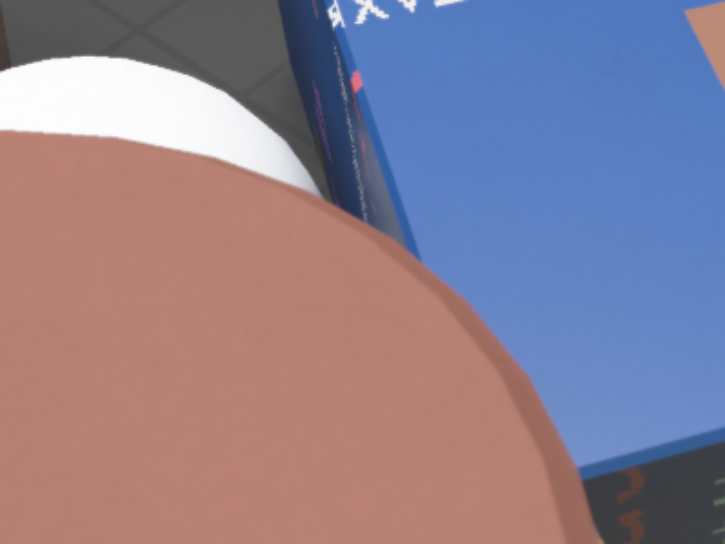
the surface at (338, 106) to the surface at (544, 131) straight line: 0.04 meters
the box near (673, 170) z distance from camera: 0.169 meters
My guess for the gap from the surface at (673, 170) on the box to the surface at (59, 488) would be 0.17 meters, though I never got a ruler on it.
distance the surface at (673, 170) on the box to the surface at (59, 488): 0.08 meters
